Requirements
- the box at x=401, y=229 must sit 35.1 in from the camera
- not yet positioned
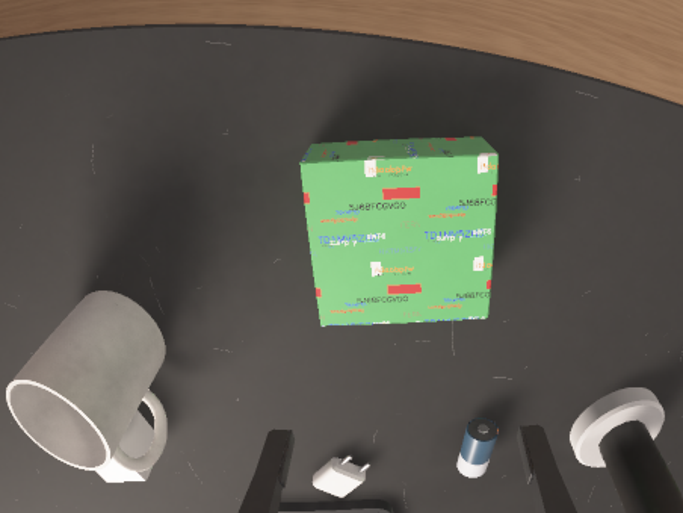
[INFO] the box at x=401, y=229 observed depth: 8.8 in
